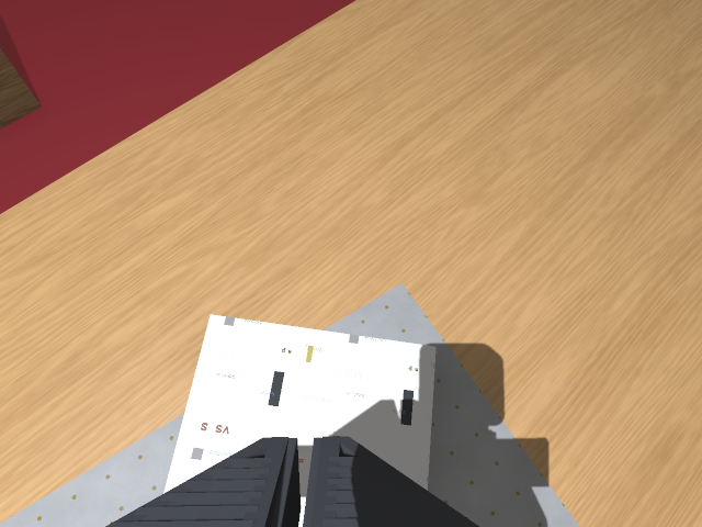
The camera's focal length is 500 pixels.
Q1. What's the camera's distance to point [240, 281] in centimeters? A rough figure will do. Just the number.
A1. 40

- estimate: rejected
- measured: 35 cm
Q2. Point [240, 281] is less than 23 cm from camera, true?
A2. No

